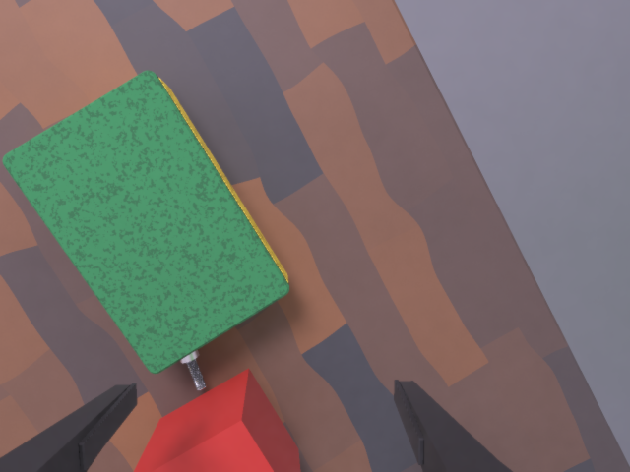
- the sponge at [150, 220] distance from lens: 192 millimetres.
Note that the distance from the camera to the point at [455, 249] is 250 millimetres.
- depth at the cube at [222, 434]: 192 millimetres.
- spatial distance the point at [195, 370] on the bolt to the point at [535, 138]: 959 millimetres.
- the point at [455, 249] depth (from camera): 250 millimetres.
